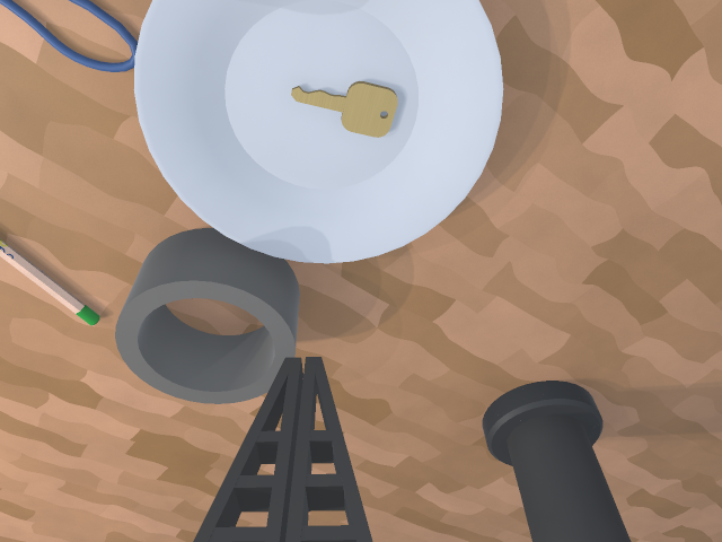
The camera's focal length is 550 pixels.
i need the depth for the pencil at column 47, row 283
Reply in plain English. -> Relative to the camera, the pencil at column 47, row 283 sits at a depth of 329 millimeters.
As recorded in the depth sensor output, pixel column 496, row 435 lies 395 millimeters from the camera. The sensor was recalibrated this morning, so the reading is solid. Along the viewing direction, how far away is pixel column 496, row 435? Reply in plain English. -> The camera sees pixel column 496, row 435 at a depth of 395 millimeters.
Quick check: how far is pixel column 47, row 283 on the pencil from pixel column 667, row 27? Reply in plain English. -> The segment joining pixel column 47, row 283 on the pencil and pixel column 667, row 27 has a length of 340 millimeters.
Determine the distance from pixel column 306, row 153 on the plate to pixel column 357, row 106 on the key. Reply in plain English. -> Straight-line distance, pixel column 306, row 153 on the plate to pixel column 357, row 106 on the key: 35 millimeters.
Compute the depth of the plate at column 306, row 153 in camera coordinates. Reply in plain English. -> The z-distance from the camera to the plate at column 306, row 153 is 268 millimeters.
